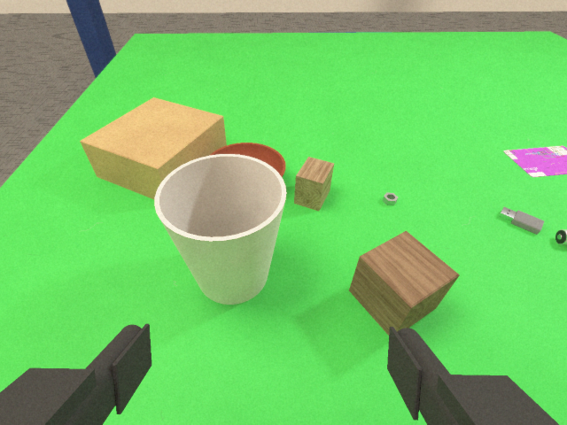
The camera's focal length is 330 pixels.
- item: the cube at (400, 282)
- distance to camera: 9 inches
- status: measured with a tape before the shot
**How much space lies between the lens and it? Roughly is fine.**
9 inches

